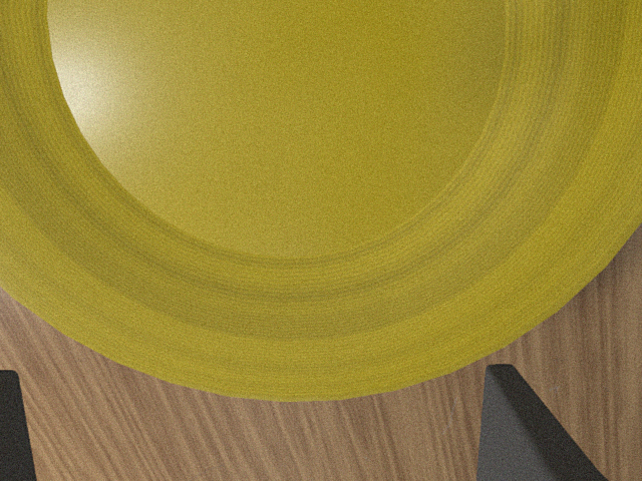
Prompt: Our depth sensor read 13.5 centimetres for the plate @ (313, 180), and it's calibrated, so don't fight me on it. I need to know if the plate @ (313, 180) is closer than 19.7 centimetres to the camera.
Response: yes

